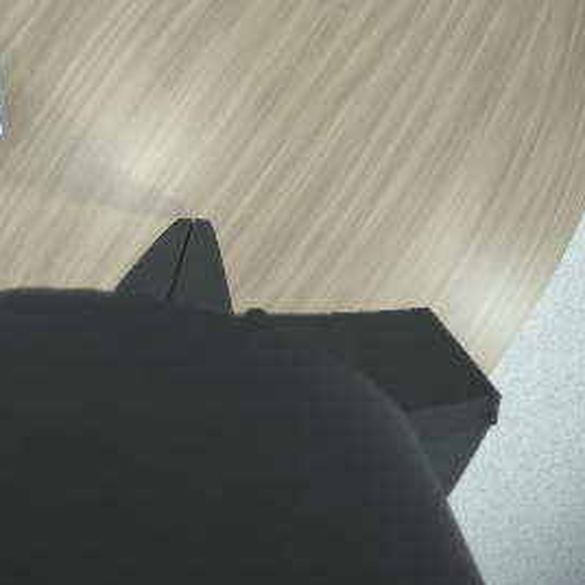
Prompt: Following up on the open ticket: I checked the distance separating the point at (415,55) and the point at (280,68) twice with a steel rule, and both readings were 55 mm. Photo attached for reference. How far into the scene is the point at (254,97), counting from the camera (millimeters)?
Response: 127 mm

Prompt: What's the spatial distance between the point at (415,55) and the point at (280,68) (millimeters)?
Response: 55 mm

